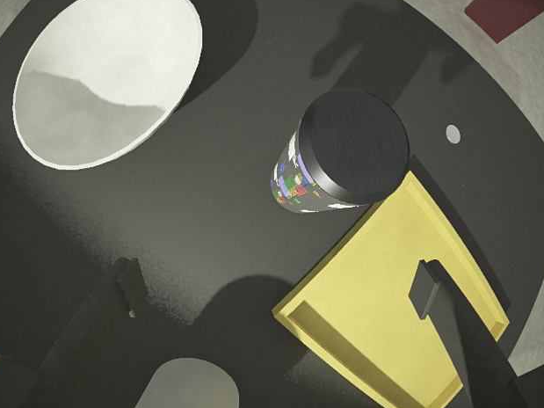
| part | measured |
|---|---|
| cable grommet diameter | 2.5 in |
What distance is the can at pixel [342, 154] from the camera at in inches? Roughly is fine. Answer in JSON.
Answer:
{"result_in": 4}
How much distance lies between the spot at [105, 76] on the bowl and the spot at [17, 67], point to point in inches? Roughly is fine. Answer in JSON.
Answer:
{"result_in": 6}
